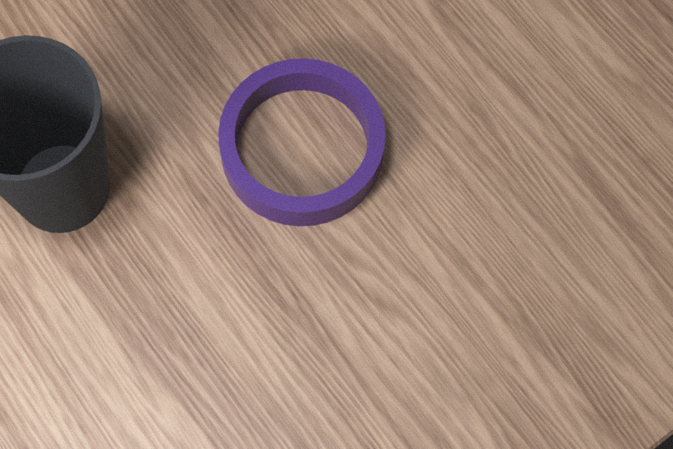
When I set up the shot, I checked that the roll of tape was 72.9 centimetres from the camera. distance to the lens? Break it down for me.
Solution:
Distance from the camera ≈ 72.9 cm, as given
There's nothing to calculate: the depth is 72.9 cm.
